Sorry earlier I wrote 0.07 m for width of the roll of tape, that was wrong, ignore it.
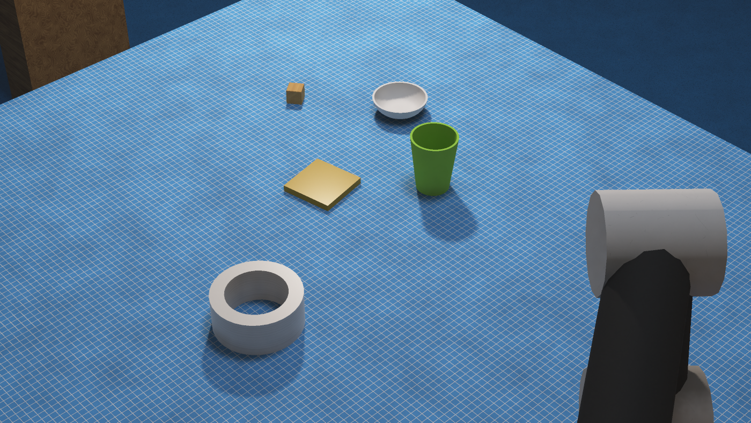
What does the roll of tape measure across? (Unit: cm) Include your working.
Distance ≈ 143.2 cm
Edges: (210, 310), (304, 305)
Size in pixels = √((304 - 210)² + (310 - 305)²) = 94 px
Focal length ≈ 1230 px
True size = distance · size in pixels / focal length = 143.2 · 94 / 1230 = 10.9 cm
